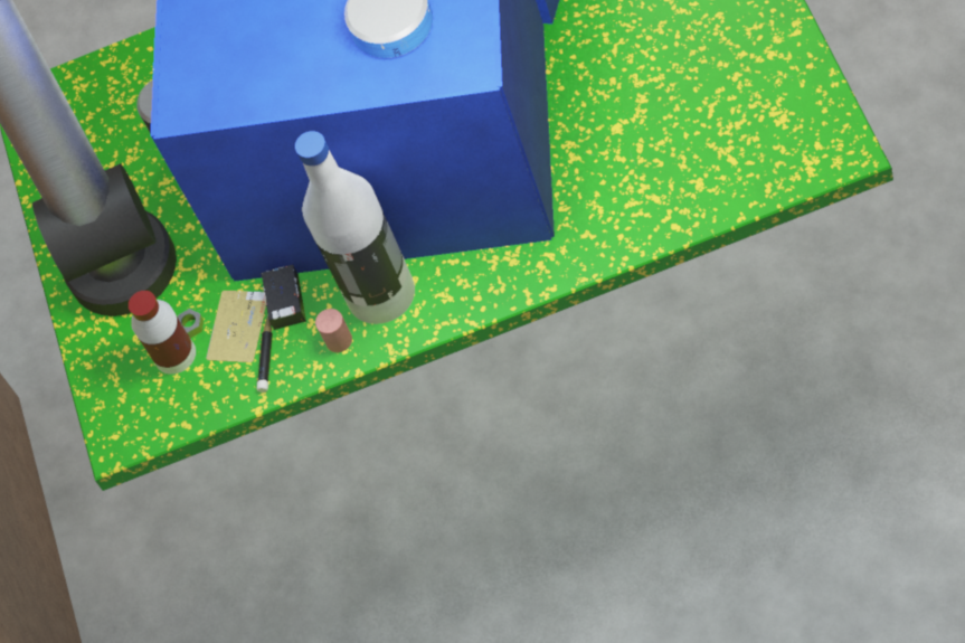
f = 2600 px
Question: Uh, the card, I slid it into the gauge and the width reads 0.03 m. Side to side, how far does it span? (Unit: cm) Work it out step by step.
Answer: True size = 3.0 cm (as stated)
So the width is 3.0 cm.
